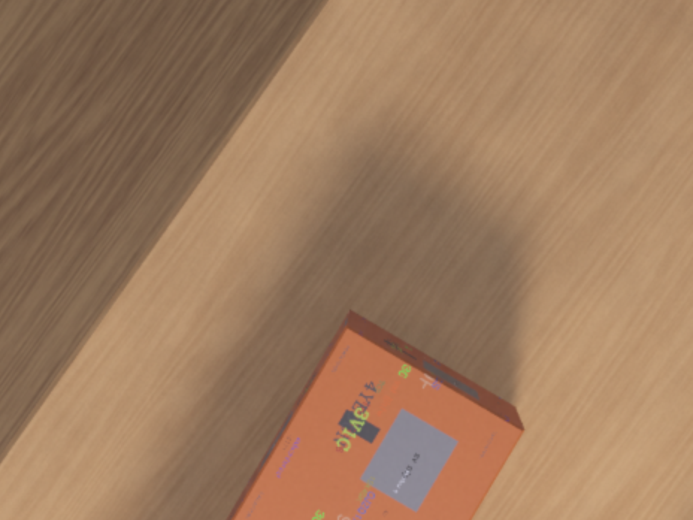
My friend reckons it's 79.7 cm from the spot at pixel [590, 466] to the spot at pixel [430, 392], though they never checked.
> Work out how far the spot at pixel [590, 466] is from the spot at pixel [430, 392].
Somewhere around 9.5 cm.
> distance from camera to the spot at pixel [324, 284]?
89.7 cm.
